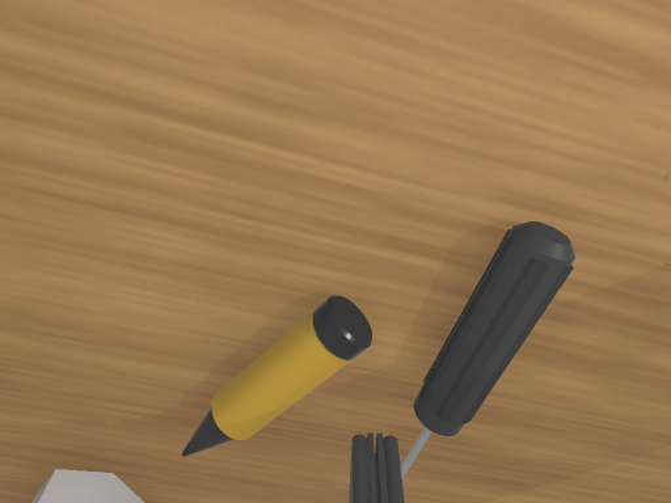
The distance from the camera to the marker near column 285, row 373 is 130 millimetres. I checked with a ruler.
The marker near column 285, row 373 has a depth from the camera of 130 millimetres.
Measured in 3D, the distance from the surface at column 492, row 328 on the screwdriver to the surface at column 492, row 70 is 63 millimetres.
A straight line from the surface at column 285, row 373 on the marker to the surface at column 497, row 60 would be 95 millimetres long.
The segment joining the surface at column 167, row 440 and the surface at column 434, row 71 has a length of 151 millimetres.
